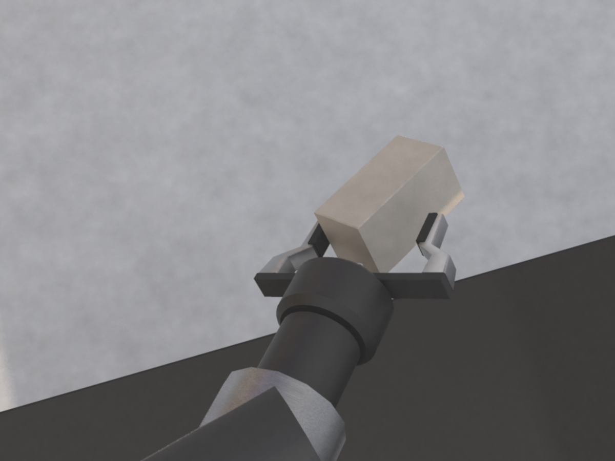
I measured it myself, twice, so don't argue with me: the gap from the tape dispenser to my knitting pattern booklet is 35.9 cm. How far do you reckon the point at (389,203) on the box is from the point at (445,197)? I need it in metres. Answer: Roughly 0.05 m.
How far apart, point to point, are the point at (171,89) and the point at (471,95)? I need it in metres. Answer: Roughly 0.436 m.
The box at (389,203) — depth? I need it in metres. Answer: Roughly 0.671 m.
